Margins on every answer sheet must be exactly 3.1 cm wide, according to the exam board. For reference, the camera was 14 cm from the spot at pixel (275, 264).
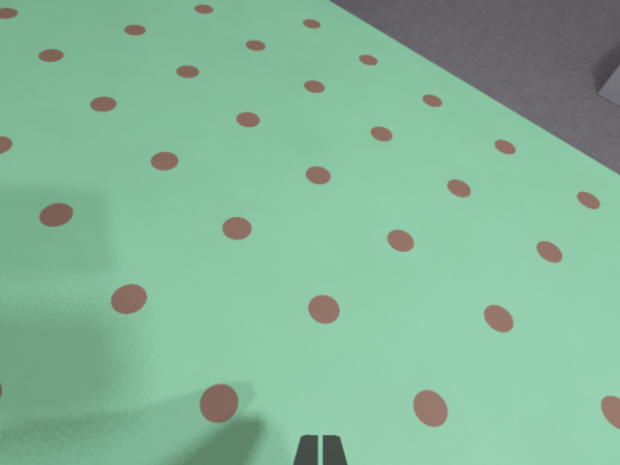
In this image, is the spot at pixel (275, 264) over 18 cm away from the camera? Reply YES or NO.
NO
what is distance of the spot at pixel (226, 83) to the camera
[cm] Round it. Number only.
19
